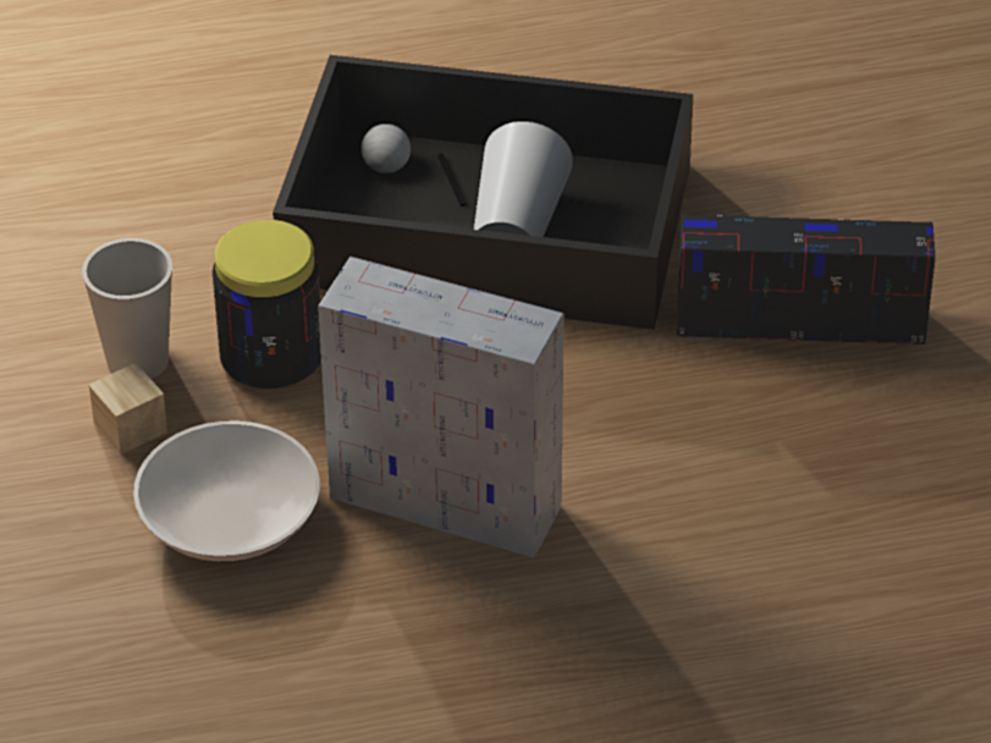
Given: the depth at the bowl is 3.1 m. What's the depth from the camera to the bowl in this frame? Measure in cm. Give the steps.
Depth ~ 310.0 cm (your figure)
There's nothing to calculate: the depth is 310.0 cm.
